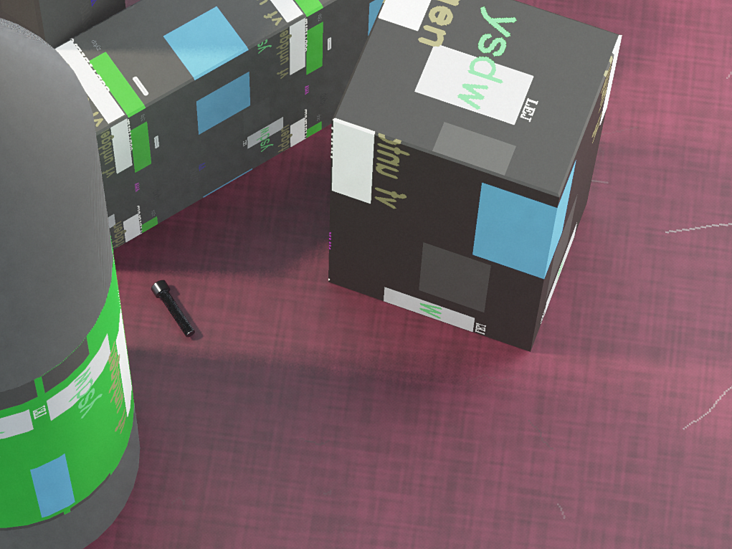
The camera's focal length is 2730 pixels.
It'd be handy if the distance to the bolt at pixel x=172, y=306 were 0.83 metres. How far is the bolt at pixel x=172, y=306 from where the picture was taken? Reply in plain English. The camera is separated from the bolt at pixel x=172, y=306 by 0.993 metres.
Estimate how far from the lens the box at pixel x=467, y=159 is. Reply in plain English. Relative to the camera, the box at pixel x=467, y=159 sits at a depth of 0.886 metres.
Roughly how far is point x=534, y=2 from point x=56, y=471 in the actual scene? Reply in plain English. The segment joining point x=534, y=2 and point x=56, y=471 has a length of 0.293 metres.
